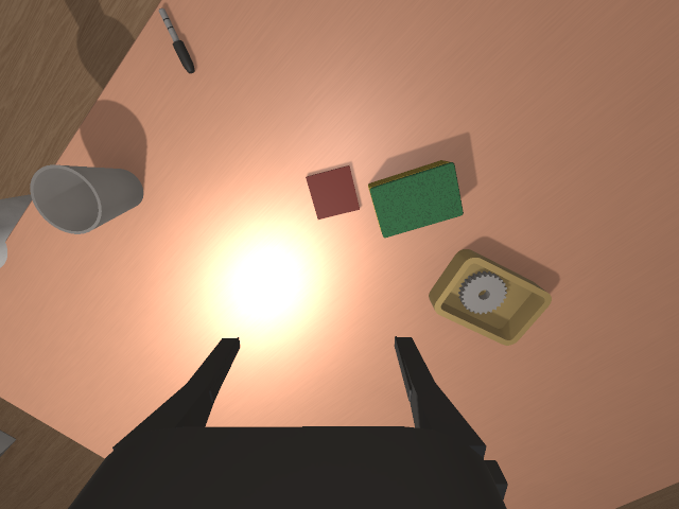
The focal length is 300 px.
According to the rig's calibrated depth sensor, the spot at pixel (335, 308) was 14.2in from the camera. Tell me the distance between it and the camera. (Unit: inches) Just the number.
14.2

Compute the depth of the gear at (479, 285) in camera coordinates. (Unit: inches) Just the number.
13

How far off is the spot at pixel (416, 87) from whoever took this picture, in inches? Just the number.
10.8

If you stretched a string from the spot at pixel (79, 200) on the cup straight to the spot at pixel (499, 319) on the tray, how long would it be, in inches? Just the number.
18.4

